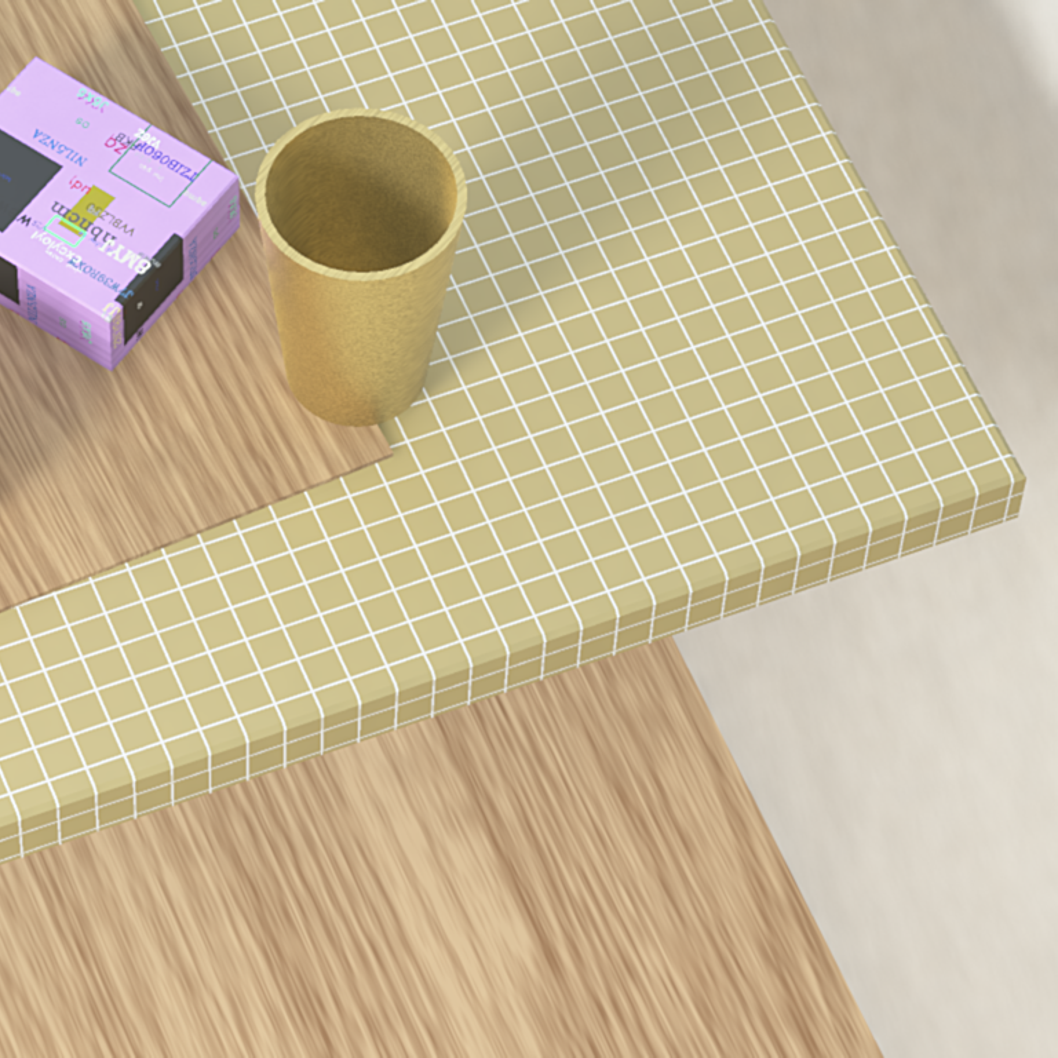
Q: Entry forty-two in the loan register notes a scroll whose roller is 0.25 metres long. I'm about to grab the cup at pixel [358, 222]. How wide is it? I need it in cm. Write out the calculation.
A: Depth ≈ 168.0 cm
Edges: (271, 282), (455, 249)
Size in the image = √((455 - 271)² + (282 - 249)²) = 187 px
Focal length ≈ 5410 px
Real size = depth · size in the image / focal length = 168.0 · 187 / 5410 = 5.8 cm
